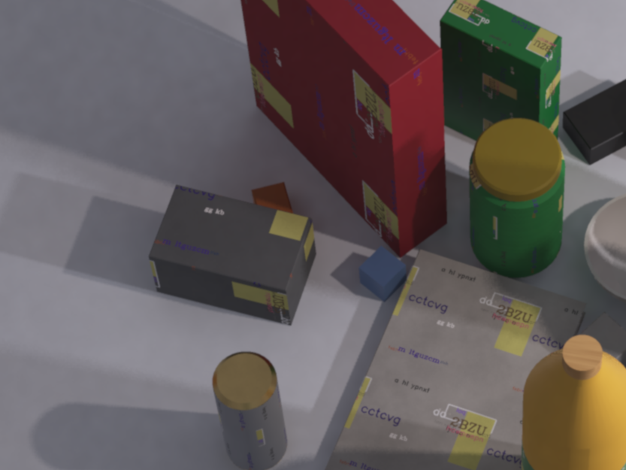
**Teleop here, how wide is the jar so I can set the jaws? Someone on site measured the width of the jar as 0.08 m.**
The width across the jar works out to 0.08 m.

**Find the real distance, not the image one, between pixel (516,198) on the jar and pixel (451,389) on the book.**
The direct distance between pixel (516,198) on the jar and pixel (451,389) on the book works out to 0.18 m.

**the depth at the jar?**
Measured from the camera, the jar is 2.29 m away.

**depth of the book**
The depth of the book is 2.35 m.

